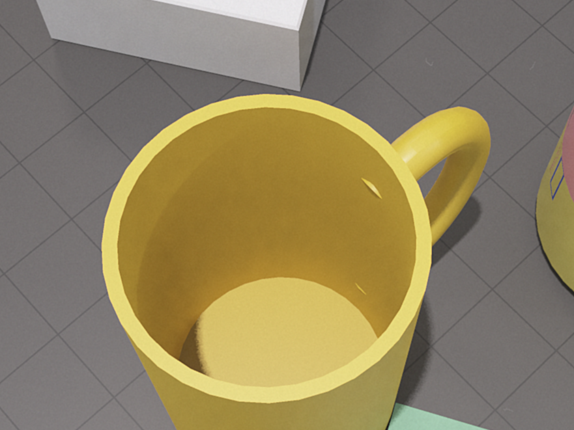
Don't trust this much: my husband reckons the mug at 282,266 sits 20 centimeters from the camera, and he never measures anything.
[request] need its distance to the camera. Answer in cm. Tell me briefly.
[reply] The mug at 282,266 sits 34 centimeters from the camera.
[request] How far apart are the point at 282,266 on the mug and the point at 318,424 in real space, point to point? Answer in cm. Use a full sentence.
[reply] The vector from the point at 282,266 on the mug to the point at 318,424 has a length of 9.5 centimeters.
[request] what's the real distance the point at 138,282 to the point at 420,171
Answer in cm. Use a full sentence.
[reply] Measured point to point, the point at 138,282 and the point at 420,171 are 6.7 centimeters apart.
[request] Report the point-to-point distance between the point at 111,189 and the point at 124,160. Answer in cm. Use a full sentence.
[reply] Going straight from the point at 111,189 to the point at 124,160 covers 1 centimeter.
